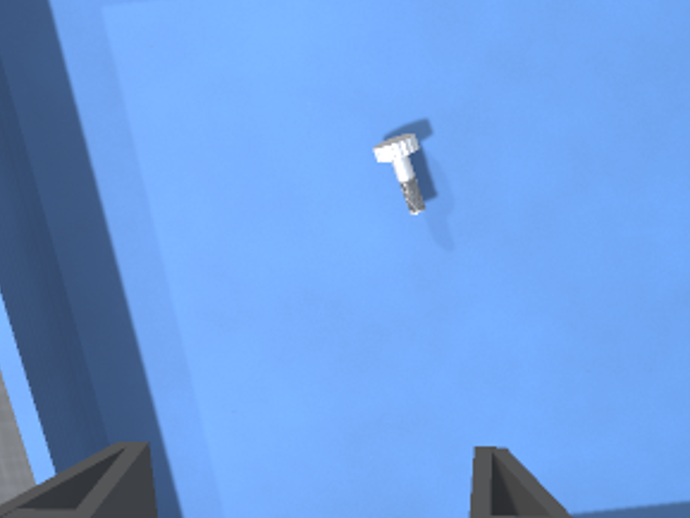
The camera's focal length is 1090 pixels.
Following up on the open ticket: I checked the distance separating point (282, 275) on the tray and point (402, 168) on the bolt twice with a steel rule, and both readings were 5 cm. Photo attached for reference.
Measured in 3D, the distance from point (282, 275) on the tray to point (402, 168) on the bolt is 5 cm.
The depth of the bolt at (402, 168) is 30 cm.
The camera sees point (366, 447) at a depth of 34 cm.
